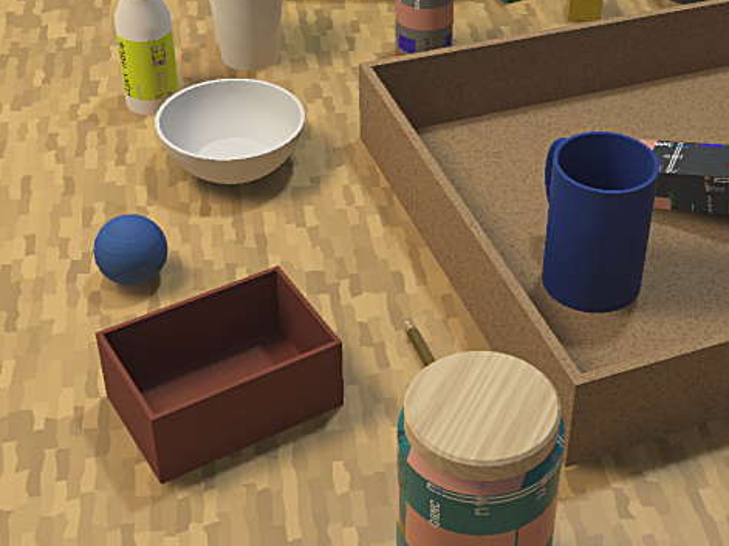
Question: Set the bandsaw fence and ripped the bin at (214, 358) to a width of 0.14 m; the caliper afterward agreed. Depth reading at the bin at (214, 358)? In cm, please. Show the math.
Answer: Actual size ≈ 14.0 cm (your figure)
Opposite edges: (118, 413), (325, 322)
Size in pixels = √((325 - 118)² + (413 - 322)²) = 226 px
Focal length ≈ 1310 px
Depth = focal length × actual size / size in pixels = 1310 × 14.0 / 226 = 81.2 cm
